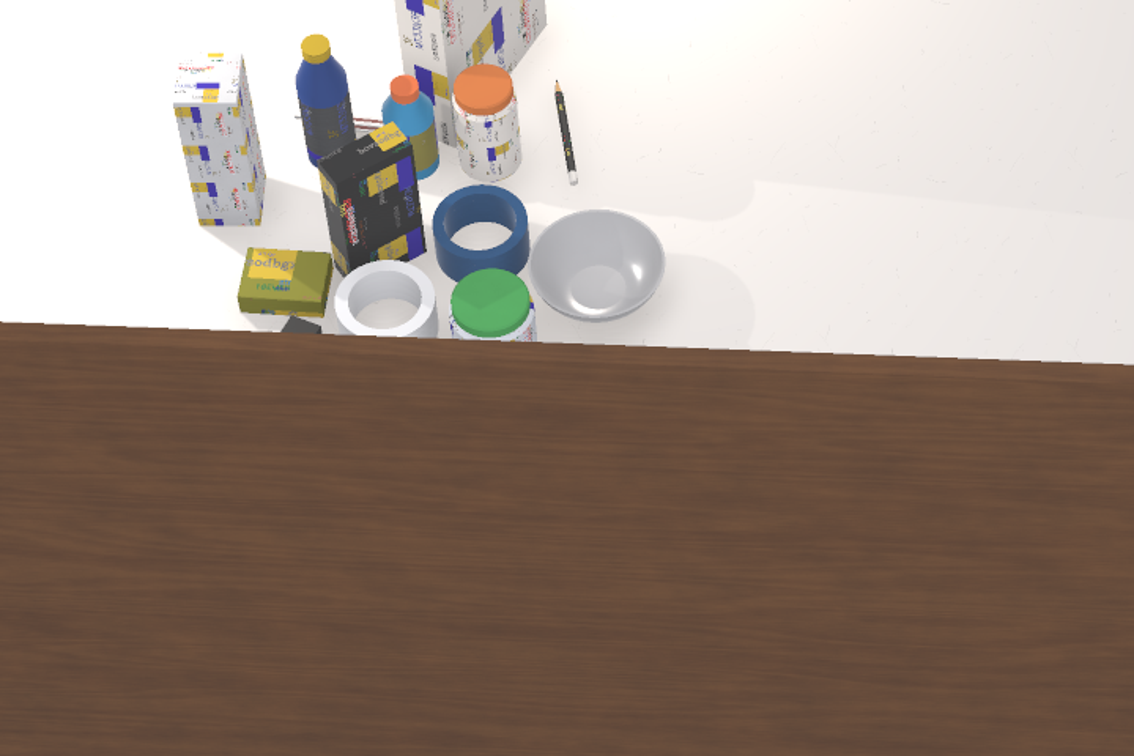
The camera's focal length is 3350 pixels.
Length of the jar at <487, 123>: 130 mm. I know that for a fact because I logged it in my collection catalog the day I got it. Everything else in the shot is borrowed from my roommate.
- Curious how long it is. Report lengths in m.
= 0.13
